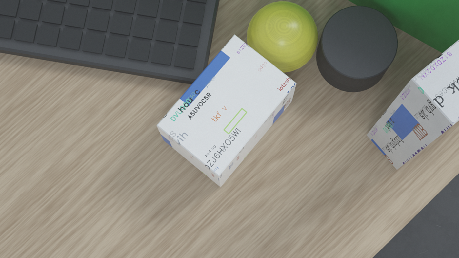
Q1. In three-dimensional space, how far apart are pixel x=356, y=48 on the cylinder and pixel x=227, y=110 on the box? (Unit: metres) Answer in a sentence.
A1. I'd say 0.115 meters.

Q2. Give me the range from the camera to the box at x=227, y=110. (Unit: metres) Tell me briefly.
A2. 0.616 meters, roughly.

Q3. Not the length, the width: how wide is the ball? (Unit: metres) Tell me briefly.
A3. Roughly 0.055 meters.

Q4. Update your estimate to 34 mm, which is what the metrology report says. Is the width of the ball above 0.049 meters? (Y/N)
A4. N

